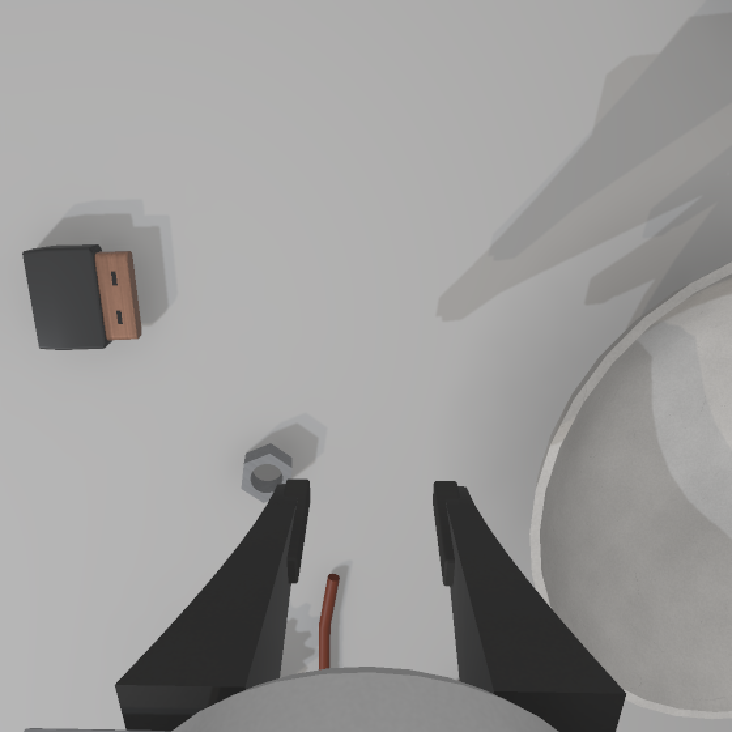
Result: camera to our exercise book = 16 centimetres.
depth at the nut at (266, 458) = 20.3 centimetres
